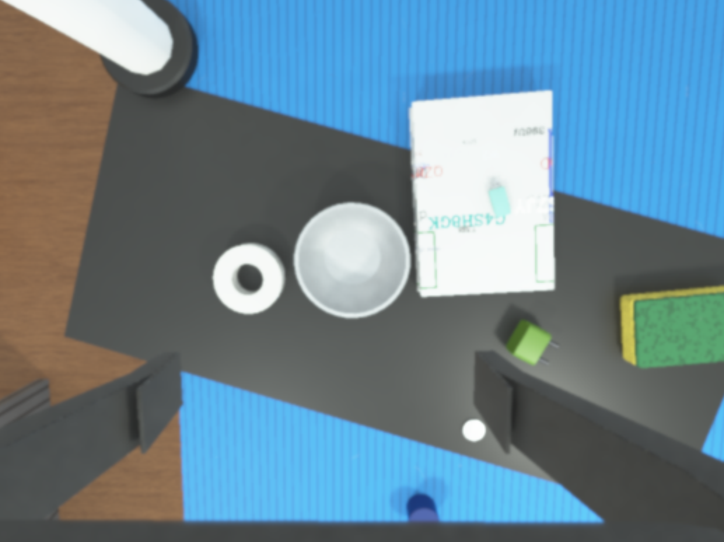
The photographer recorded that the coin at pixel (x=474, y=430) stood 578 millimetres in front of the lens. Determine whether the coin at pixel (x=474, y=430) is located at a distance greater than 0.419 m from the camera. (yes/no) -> yes
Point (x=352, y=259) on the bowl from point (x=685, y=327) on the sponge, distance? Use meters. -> 0.391 m
